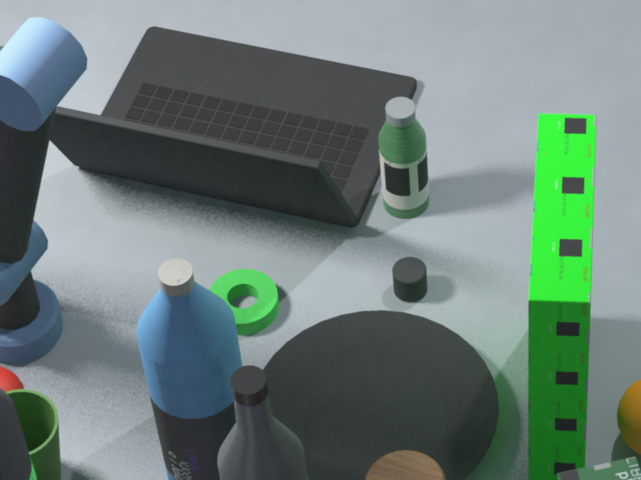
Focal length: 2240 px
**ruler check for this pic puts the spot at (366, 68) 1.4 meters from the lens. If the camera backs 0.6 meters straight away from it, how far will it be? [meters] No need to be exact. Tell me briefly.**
That comes to 2 meters.

